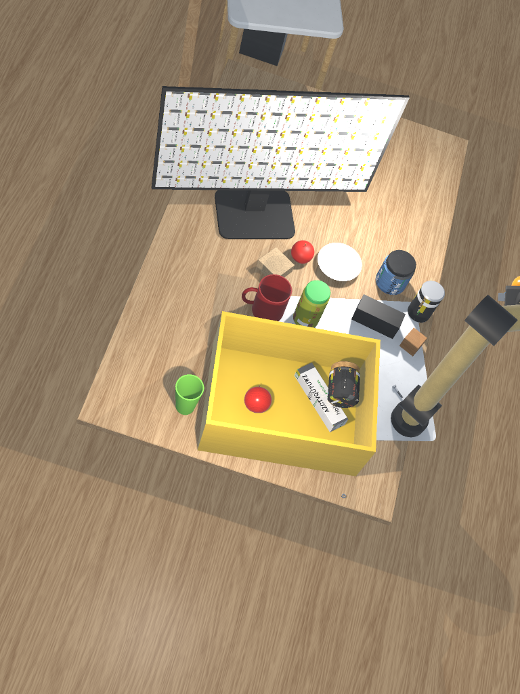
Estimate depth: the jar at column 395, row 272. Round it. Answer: 2.3 m
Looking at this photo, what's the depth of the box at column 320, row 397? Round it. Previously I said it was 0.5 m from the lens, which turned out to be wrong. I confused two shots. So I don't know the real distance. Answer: 2.2 m
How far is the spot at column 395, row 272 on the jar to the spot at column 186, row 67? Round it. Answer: 1.1 m
